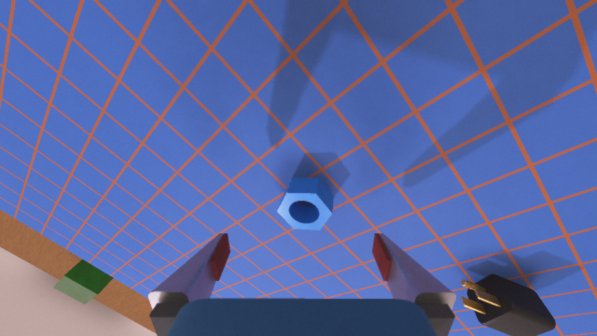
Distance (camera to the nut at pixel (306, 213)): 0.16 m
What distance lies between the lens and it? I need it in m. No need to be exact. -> 0.16 m
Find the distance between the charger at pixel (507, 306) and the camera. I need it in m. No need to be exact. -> 0.15 m
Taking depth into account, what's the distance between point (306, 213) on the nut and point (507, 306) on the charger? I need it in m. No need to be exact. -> 0.15 m
